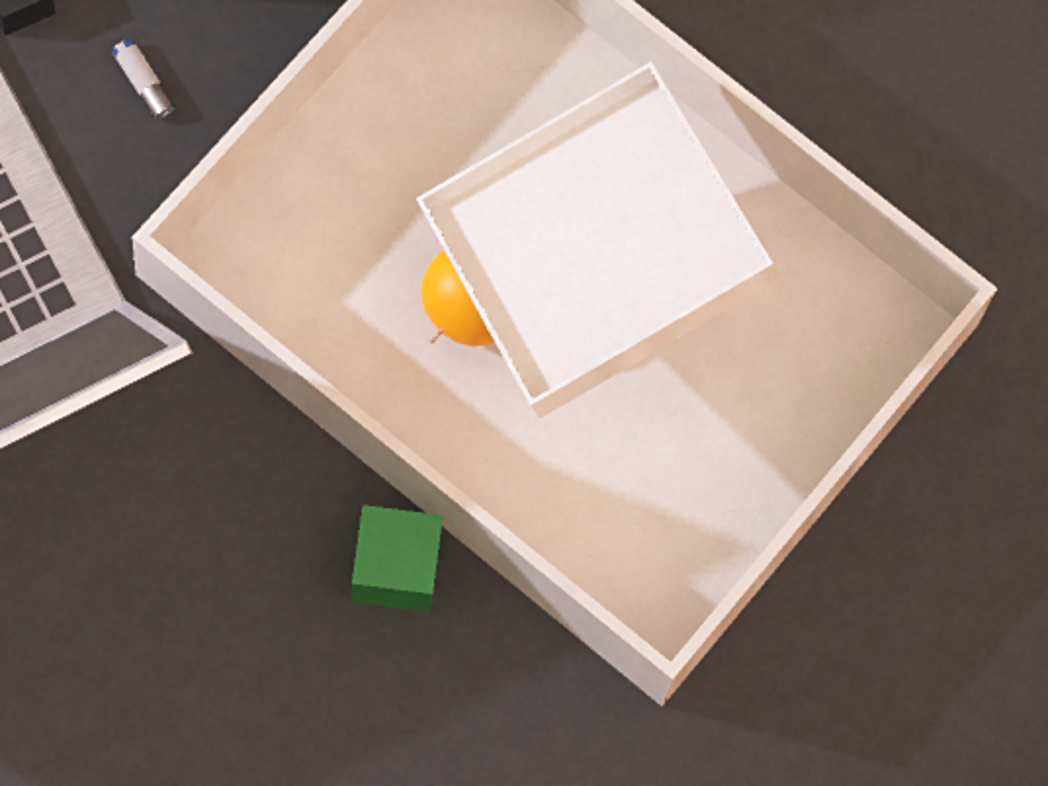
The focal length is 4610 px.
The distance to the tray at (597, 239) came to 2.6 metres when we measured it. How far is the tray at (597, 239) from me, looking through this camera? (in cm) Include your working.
Depth ≈ 260.0 cm (your figure)
So the depth is 260.0 cm.
